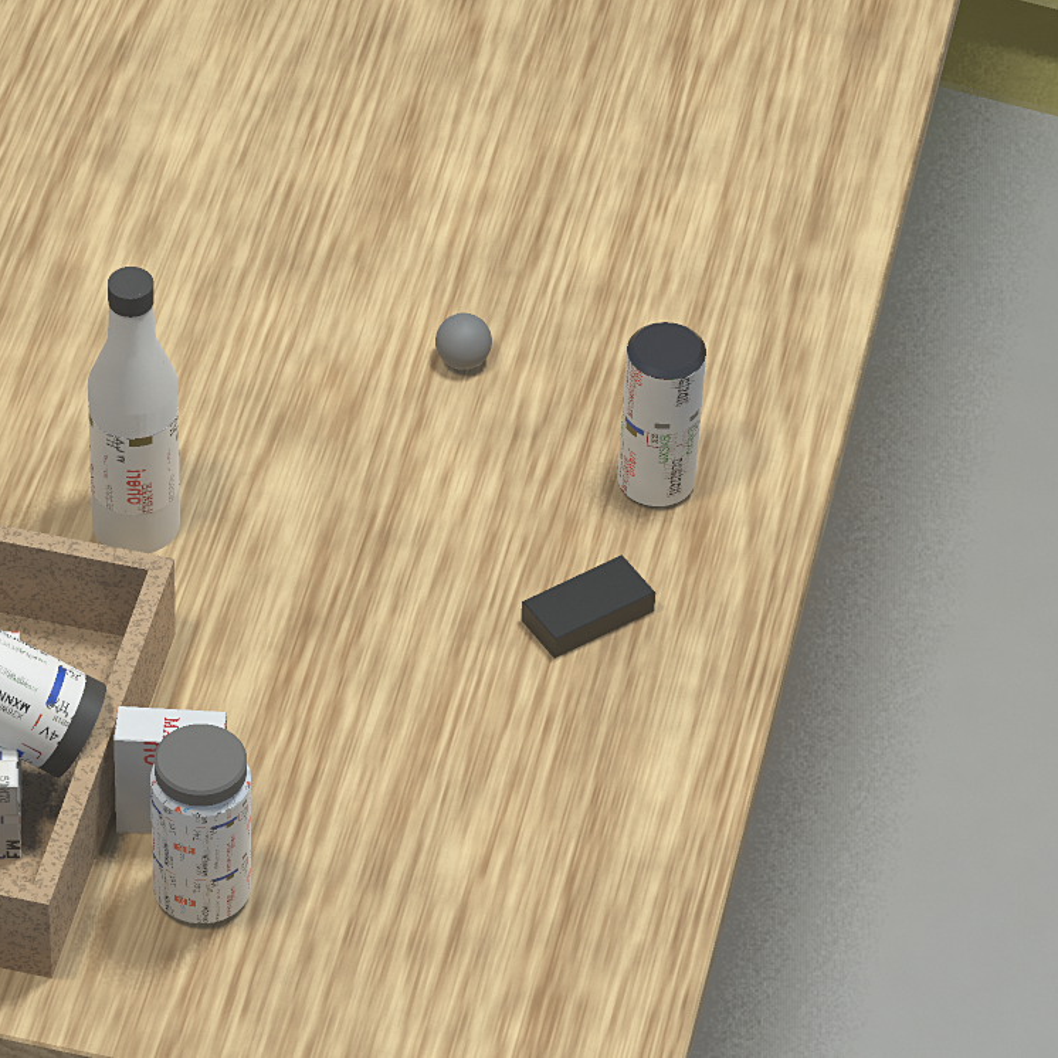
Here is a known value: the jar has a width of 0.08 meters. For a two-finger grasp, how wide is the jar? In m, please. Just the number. 0.08
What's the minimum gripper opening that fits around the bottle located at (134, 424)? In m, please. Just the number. 0.08
